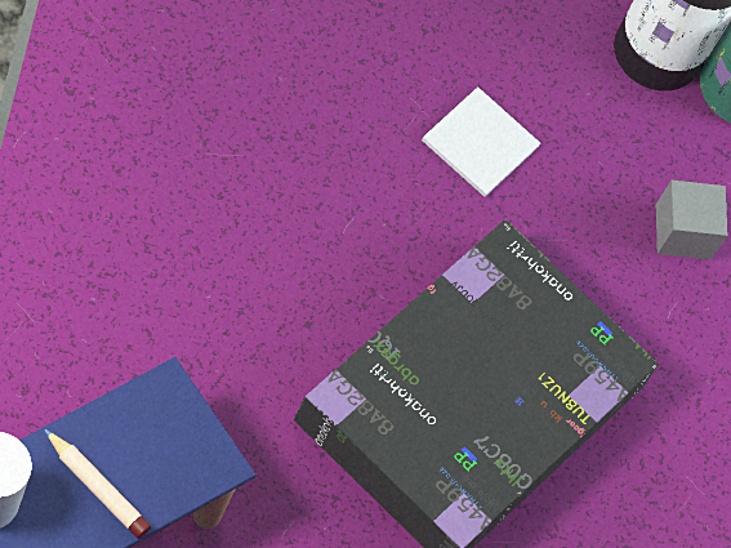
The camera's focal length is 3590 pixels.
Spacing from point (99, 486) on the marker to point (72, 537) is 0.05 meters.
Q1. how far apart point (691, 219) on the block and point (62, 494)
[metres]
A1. 0.7 meters

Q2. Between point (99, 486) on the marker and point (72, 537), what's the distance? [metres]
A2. 0.05 meters

